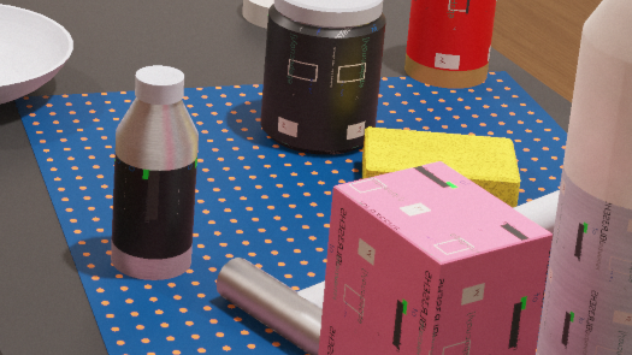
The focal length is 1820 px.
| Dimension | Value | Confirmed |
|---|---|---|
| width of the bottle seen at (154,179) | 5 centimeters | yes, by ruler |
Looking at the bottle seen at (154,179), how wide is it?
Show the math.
Real size = 5.0 cm (given)
Answer: 5.0 cm
